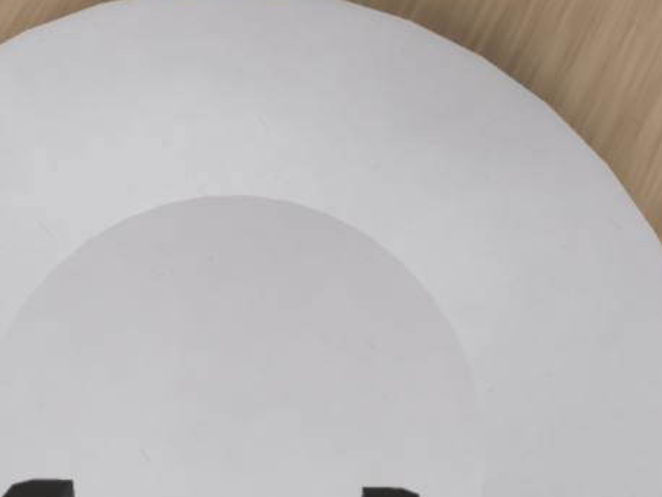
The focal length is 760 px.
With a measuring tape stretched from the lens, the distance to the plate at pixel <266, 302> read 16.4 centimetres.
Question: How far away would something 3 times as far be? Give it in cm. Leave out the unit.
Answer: 49.2

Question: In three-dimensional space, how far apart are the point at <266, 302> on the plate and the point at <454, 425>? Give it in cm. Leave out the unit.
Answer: 4.7

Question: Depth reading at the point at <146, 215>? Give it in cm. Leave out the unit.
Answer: 16.7

